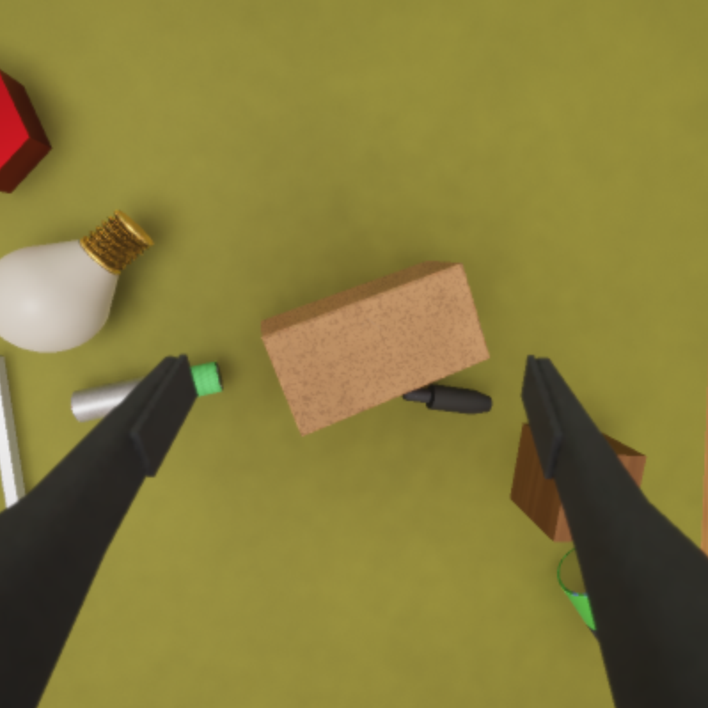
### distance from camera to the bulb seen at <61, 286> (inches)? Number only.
5.7

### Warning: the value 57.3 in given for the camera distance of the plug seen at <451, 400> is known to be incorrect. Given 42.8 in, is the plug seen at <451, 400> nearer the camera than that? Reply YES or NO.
YES.

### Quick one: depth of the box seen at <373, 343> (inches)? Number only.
6.1

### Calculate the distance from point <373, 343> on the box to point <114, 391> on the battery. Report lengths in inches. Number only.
3.3

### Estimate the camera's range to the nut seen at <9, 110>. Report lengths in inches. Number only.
5.6

